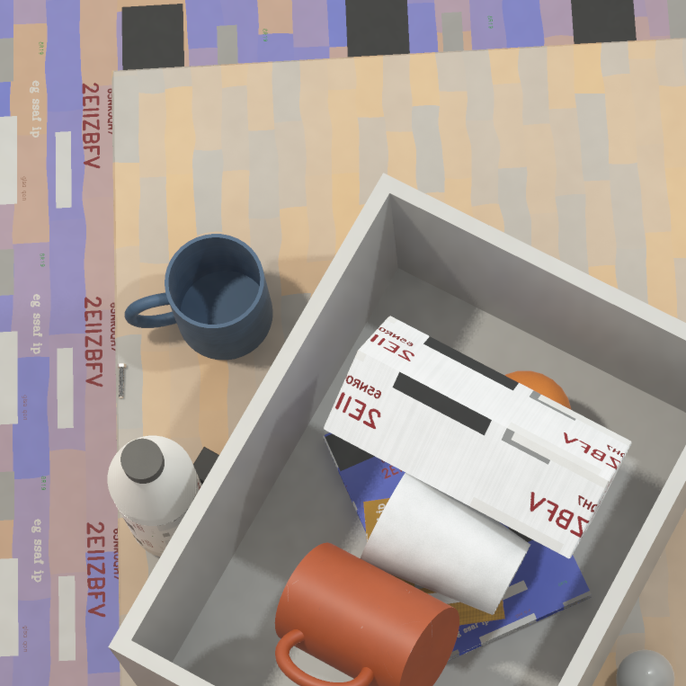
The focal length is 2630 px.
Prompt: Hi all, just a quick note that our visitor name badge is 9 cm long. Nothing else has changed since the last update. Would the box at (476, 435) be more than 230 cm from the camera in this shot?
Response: Nope

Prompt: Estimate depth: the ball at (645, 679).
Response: Roughly 194 cm

